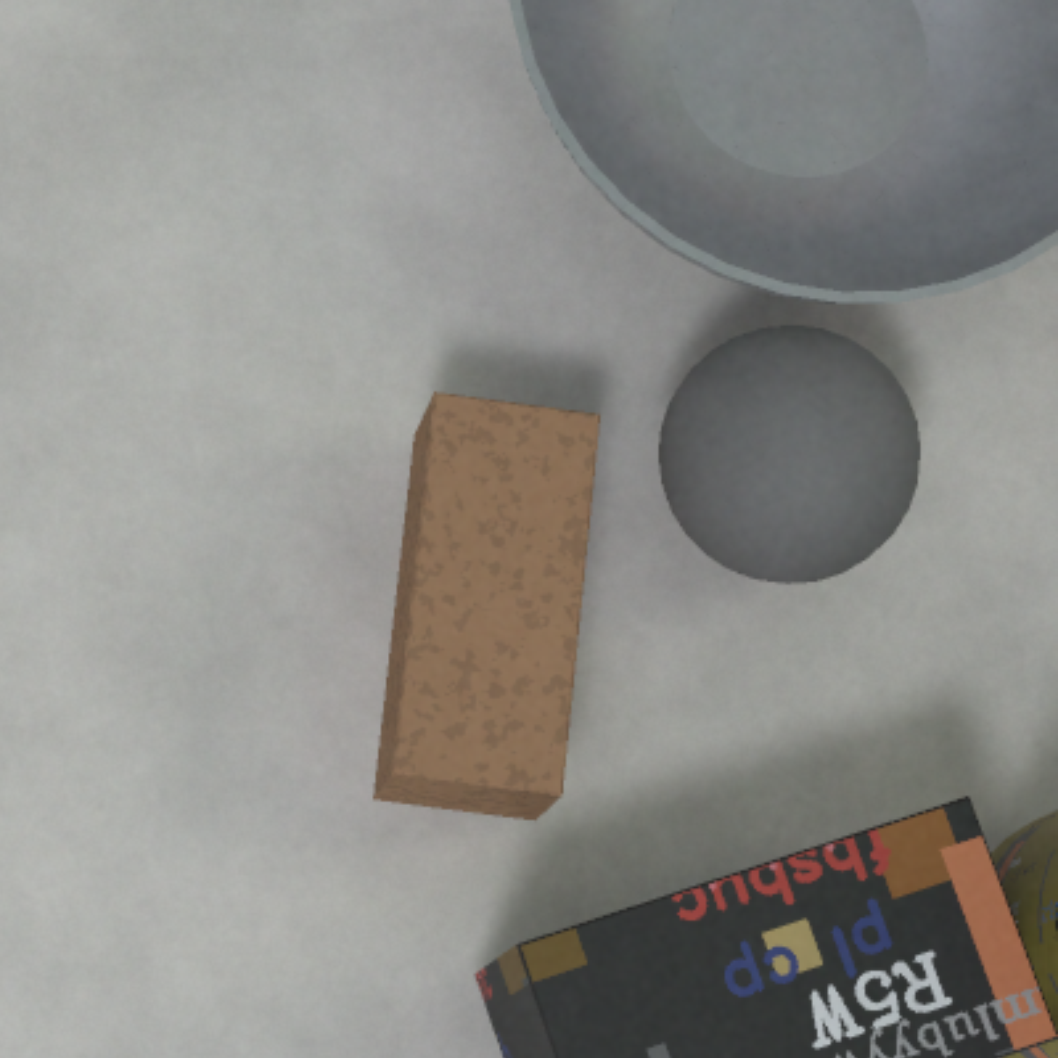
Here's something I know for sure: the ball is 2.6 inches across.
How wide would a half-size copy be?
That comes to 1.3 inches.
